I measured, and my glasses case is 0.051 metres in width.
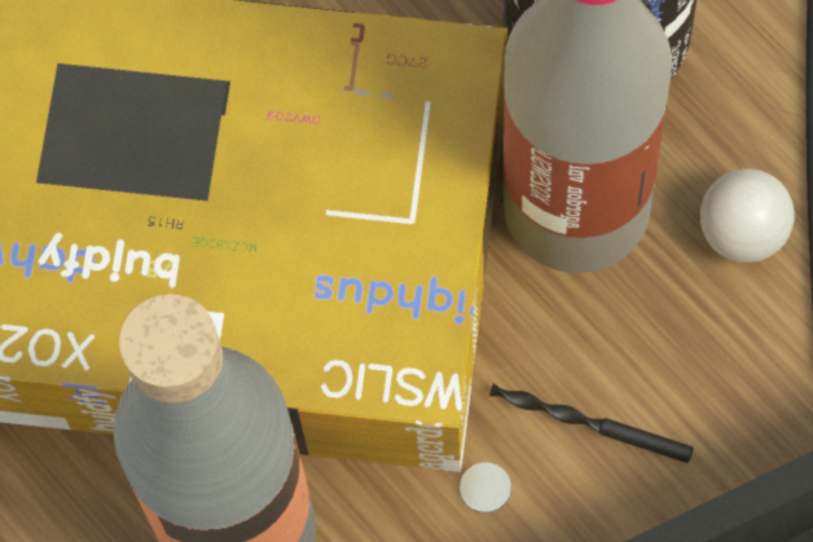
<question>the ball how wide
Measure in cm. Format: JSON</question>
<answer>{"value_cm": 3.7}</answer>
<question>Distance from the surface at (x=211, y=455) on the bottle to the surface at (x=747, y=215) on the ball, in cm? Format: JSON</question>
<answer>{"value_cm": 27}</answer>
